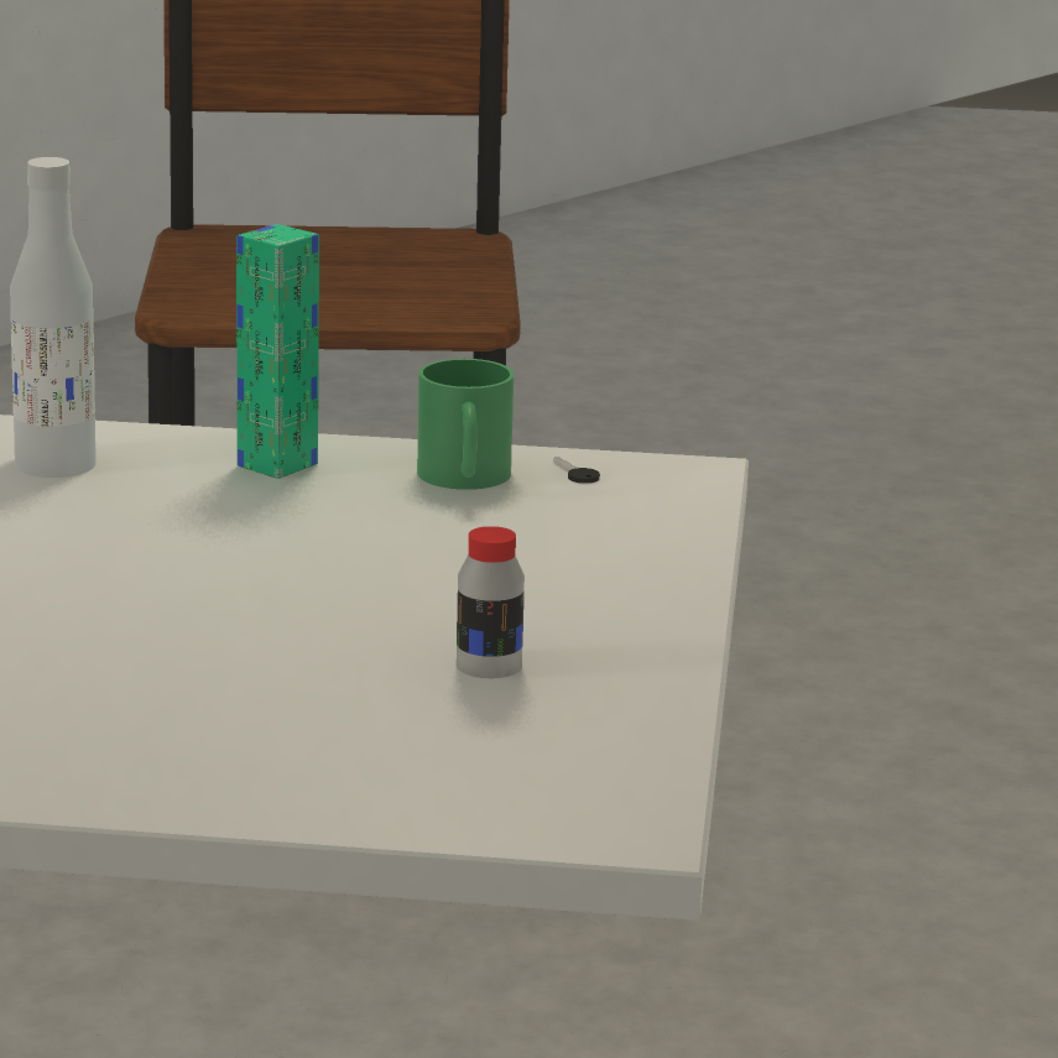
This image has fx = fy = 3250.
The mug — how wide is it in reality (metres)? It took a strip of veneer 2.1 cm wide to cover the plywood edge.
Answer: 0.07 metres
